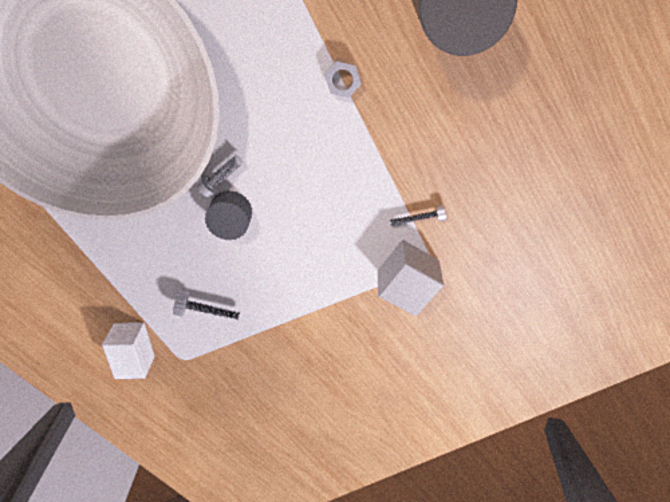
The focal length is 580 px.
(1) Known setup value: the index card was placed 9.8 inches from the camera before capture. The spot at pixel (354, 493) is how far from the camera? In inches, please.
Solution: About 79.6 inches.
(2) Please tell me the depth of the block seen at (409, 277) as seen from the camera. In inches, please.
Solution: About 15.4 inches.
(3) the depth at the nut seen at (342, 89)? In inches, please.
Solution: About 13.8 inches.
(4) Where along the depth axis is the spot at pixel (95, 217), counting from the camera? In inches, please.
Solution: About 14.6 inches.
